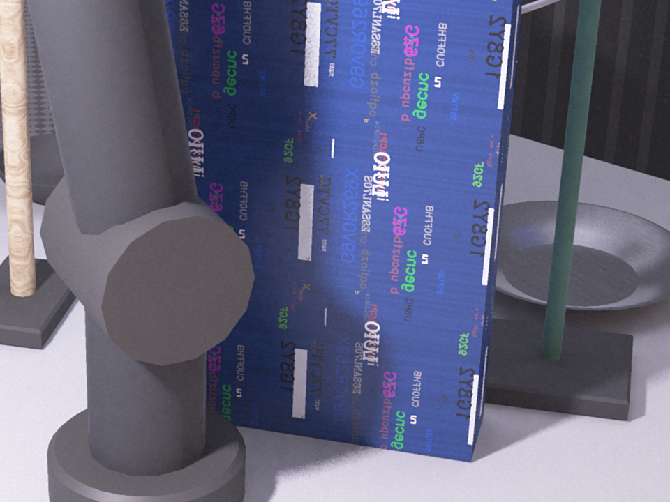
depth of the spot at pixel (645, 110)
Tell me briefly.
The depth of the spot at pixel (645, 110) is 1606 mm.

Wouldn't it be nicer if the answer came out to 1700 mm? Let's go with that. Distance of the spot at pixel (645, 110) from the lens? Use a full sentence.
The distance between the lens and the spot at pixel (645, 110) is 1606 mm.

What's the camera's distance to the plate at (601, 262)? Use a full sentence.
In camera coordinates, the plate at (601, 262) has a depth of 1257 mm.

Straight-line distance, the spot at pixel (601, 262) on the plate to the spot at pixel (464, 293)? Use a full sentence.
Going straight from the spot at pixel (601, 262) on the plate to the spot at pixel (464, 293) covers 307 mm.

